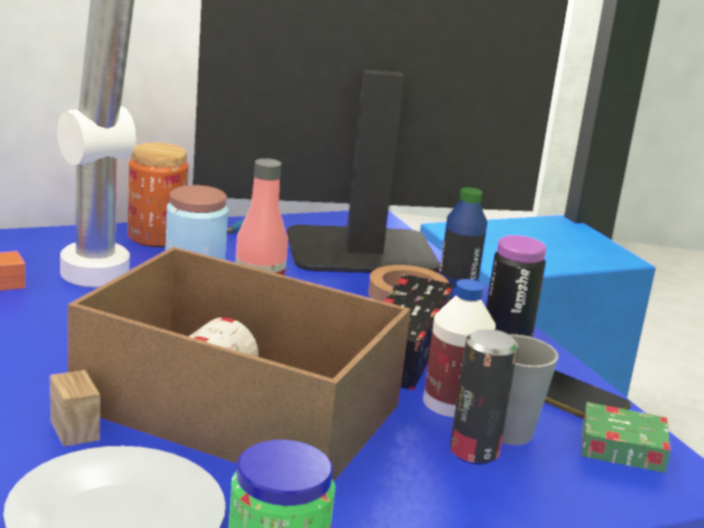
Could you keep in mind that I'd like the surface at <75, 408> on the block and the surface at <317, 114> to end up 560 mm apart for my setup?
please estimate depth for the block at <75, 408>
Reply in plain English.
Somewhere near 1066 mm.
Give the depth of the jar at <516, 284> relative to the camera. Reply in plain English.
It's about 1350 mm away.
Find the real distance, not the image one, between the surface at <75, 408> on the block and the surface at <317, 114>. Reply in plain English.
Approximately 643 mm.
